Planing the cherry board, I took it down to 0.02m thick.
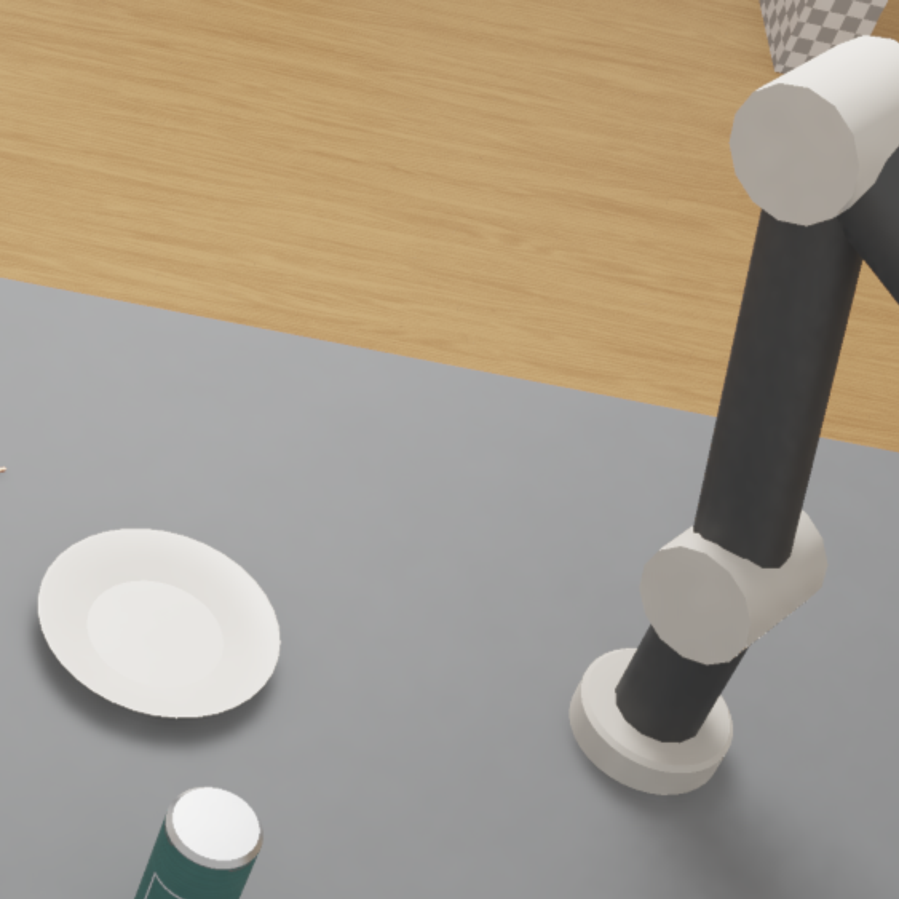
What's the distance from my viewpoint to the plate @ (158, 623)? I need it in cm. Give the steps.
Actual size ~ 18.4 cm
Endpoints: (41, 593), (278, 652)
Size in pixels = sqrt((278 - 41)**2 + (652 - 593)**2) = 244 px
Focal length ~ 2590 px
Distance = focal length * actual size / size in pixels = 2590 * 18.4 / 244 = 195.3 cm
